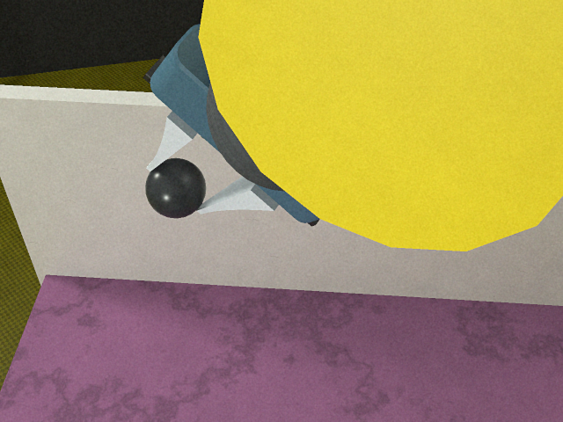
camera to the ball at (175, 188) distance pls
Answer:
Approximately 441 mm.
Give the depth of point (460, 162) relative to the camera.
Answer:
The depth is 176 mm.
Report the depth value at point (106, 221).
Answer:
Maybe 753 mm.
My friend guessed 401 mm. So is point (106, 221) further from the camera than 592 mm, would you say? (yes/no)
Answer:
yes
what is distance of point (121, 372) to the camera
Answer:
Its depth is about 736 mm.
